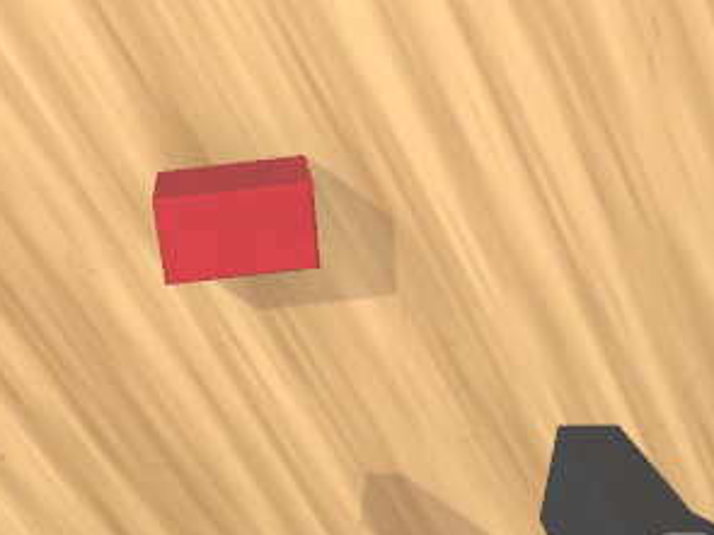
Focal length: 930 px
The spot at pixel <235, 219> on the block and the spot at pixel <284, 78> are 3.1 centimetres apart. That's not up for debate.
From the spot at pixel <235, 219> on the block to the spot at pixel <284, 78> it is 3.1 centimetres.
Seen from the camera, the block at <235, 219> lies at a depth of 17.6 centimetres.
